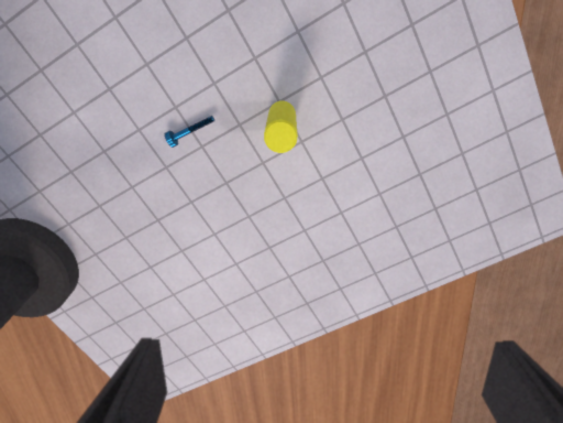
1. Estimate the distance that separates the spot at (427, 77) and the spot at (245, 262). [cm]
20.2 centimeters
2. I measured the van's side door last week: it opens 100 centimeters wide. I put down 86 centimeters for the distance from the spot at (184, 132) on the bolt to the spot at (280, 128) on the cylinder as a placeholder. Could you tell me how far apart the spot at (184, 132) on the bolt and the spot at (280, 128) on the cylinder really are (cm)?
9.1 centimeters
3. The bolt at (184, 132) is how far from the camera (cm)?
28.9 centimeters
